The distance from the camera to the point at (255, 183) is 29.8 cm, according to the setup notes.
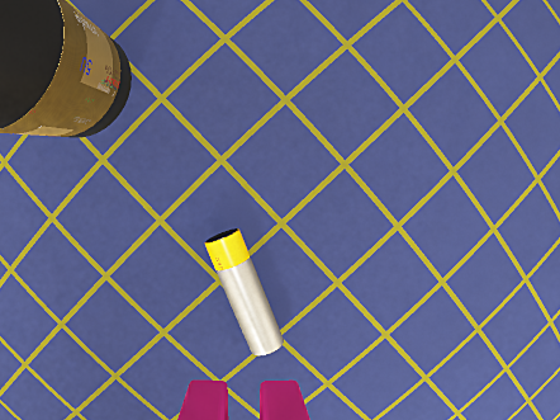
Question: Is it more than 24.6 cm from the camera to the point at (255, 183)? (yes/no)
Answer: yes

